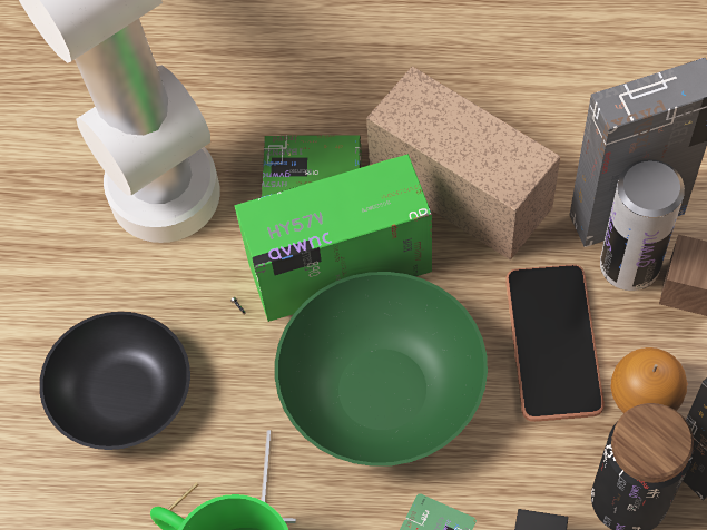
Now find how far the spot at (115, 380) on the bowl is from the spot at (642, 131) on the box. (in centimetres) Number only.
48.4
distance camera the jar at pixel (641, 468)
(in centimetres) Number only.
103.3
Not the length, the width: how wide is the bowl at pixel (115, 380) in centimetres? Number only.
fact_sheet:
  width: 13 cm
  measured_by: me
13
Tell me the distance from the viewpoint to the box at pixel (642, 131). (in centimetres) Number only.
114.8
